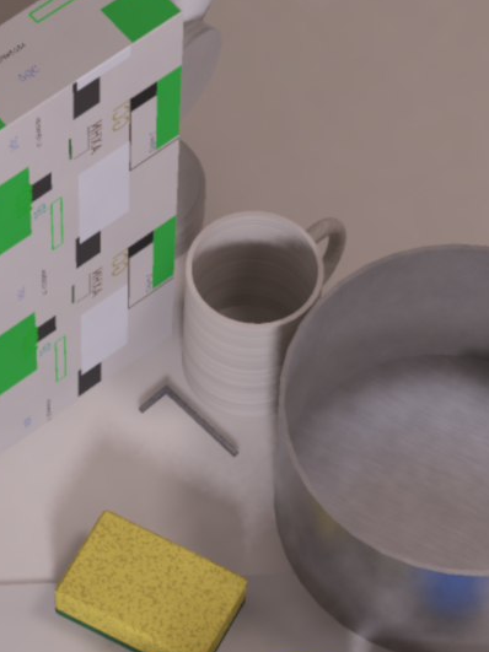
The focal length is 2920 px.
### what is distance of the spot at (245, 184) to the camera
The spot at (245, 184) sits about 5.7ft away.

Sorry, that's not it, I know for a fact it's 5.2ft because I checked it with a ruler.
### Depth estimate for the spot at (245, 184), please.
That's 5.2ft.

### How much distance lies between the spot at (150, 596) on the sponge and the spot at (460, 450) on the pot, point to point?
Straight line: 0.6ft.

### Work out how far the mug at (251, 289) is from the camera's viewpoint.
The camera is 5ft from the mug at (251, 289).

